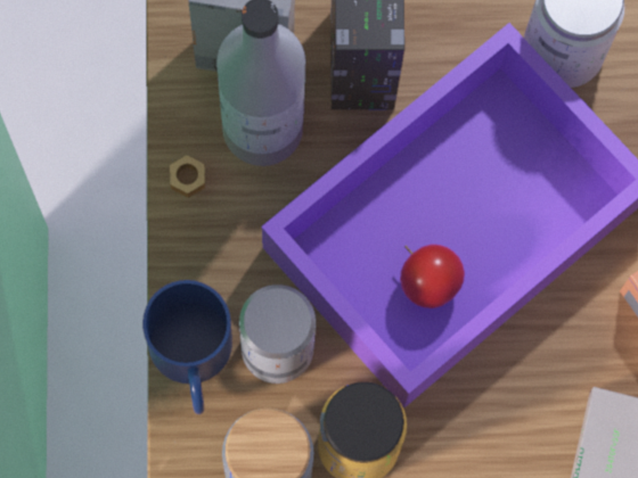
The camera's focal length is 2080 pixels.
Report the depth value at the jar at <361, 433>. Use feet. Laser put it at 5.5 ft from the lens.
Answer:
5.5
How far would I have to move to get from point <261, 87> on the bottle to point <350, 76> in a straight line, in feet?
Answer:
0.4
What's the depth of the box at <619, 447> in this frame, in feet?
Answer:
5.8
